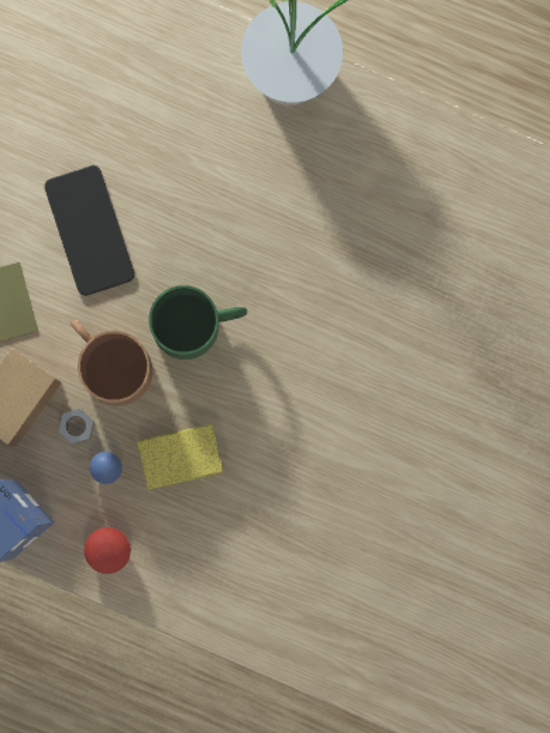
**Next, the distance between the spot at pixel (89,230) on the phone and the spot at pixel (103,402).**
0.21 m

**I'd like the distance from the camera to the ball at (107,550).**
2.35 m

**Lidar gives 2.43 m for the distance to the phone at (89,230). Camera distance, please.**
2.43 m

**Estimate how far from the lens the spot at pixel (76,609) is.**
3.35 m

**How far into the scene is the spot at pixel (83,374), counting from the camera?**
2.38 m

